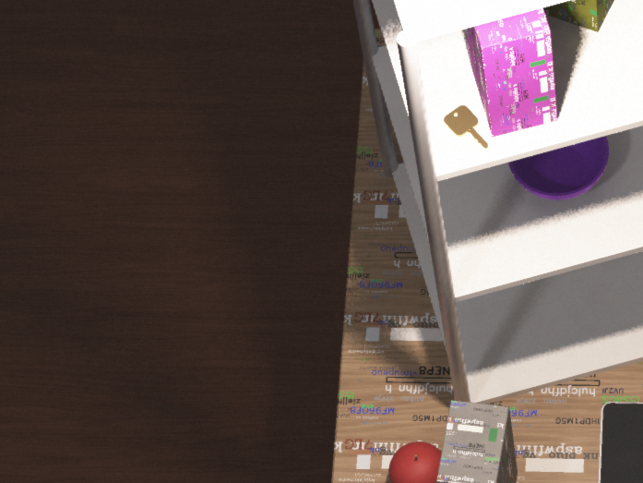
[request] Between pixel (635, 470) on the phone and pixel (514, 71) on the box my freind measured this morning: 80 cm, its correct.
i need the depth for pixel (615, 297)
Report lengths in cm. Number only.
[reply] 447
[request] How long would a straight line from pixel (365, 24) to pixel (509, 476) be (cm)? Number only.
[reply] 64
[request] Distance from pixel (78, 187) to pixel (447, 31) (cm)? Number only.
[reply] 244
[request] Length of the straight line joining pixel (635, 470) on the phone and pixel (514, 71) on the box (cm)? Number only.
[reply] 80
